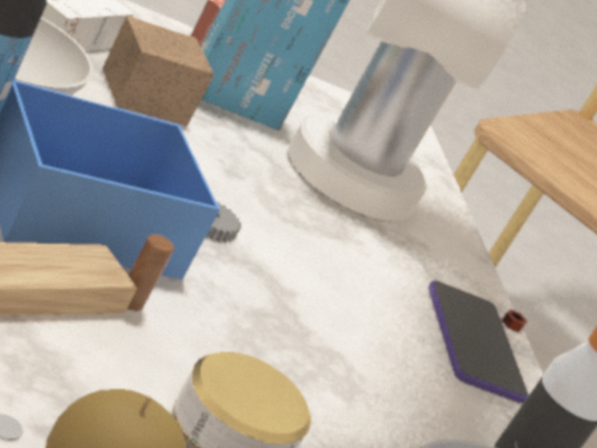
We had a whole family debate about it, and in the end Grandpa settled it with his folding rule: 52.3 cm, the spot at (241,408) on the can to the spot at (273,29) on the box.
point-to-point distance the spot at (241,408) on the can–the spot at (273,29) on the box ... 52.3 cm.
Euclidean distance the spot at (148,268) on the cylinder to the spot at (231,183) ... 26.9 cm.
